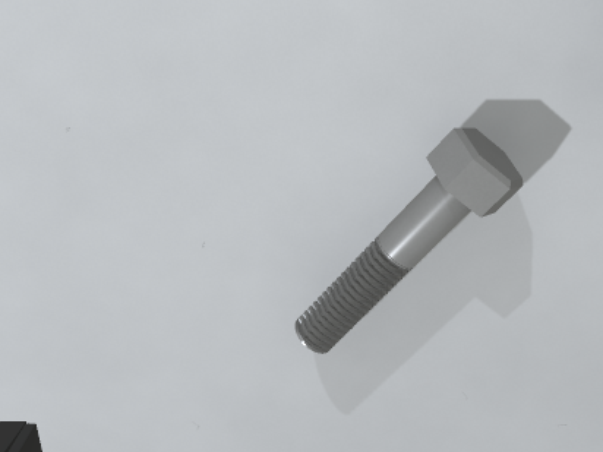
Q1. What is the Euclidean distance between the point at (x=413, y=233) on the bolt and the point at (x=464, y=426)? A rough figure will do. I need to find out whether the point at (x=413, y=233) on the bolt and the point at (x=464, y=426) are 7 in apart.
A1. about 4 in

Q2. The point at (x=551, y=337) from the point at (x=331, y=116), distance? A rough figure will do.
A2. about 4 in

